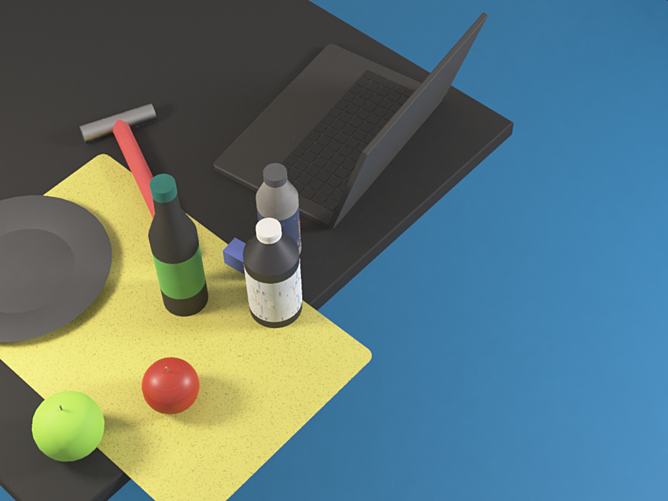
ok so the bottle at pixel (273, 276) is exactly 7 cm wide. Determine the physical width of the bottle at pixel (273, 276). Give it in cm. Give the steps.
True span = 7.0 cm, as given
Answer: 7.0 cm
